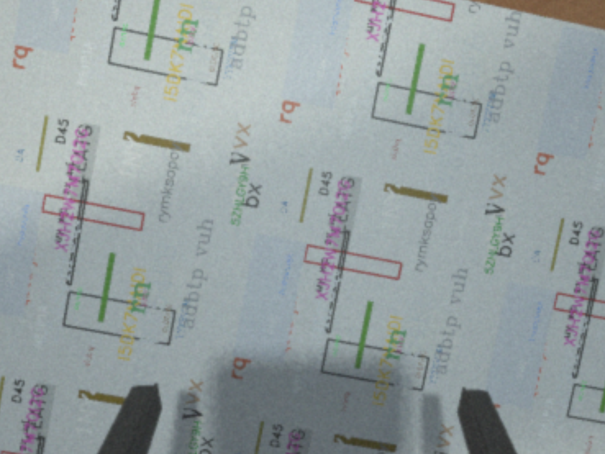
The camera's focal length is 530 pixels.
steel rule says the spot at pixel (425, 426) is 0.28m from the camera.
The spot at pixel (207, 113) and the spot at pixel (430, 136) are 0.116m apart.
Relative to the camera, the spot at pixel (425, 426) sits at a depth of 0.28m.
